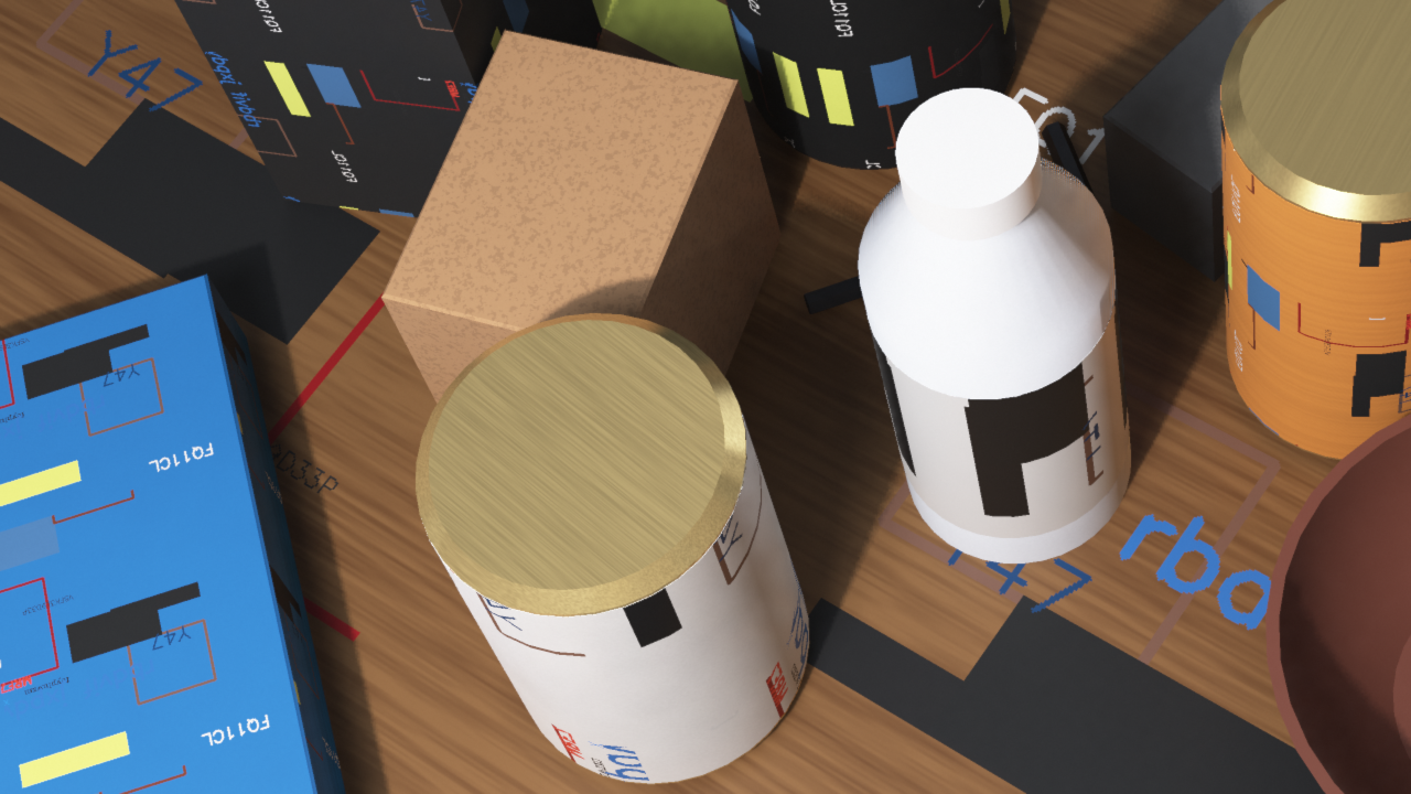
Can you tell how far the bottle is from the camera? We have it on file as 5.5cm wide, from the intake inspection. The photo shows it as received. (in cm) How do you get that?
Physical span = 5.5 cm (as stated)
Endpoints: (874, 340), (1117, 310)
Span in the image = √((1117 − 874)² + (340 − 310)²) = 245 px
Focal length ≈ 2940 px
Depth = focal length × physical span / span in the image = 2940 × 5.5 / 245 = 66.0 cm
